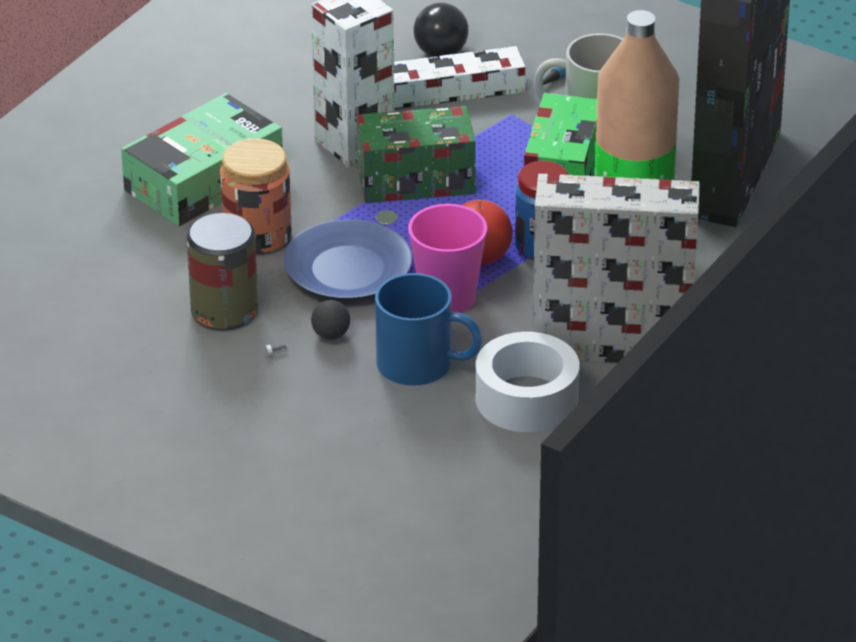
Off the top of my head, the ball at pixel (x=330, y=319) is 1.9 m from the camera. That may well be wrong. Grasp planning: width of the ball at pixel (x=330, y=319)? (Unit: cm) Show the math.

Depth ~ 384.6 cm
Opposite edges: (311, 319), (349, 319)
Size in the image = 349 - 311 = 38 px
Focal length ~ 3560 px
Real size = depth * size in the image / focal length = 384.6 * 38 / 3560 = 4.1 cm
